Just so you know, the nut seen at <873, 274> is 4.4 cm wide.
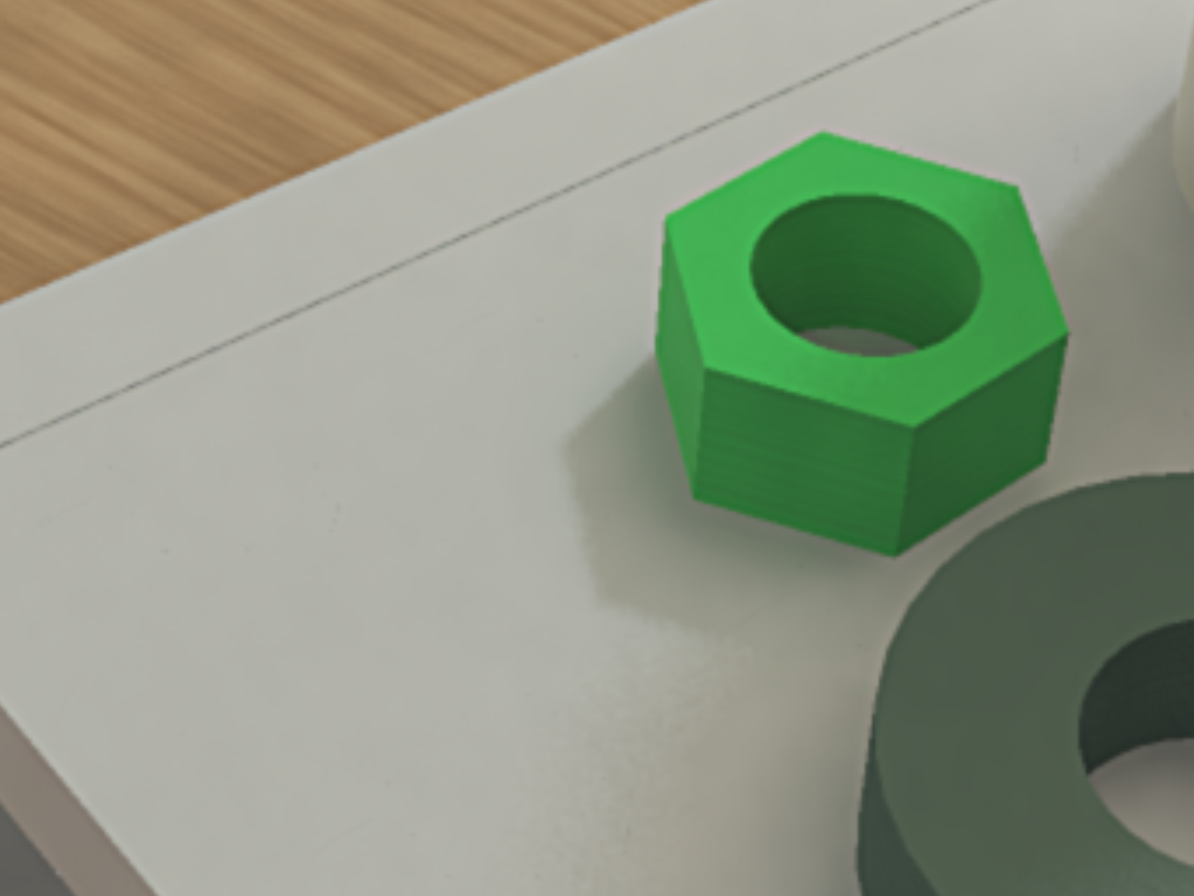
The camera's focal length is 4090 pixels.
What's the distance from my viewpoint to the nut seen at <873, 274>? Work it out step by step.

True size ≈ 4.4 cm (given)
Opposite edges: (660, 287), (1054, 400)
Size in the image = sqrt((1054 - 660)^2 + (400 - 287)^2) = 410 px
Depth = focal length * true size / size in the image = 4090 * 4.4 / 410 = 43.9 cm
